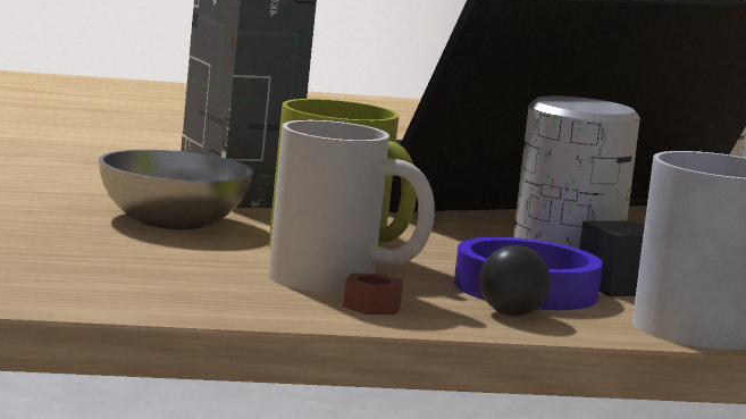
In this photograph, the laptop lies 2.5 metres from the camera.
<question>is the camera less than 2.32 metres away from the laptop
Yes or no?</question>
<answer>No.</answer>
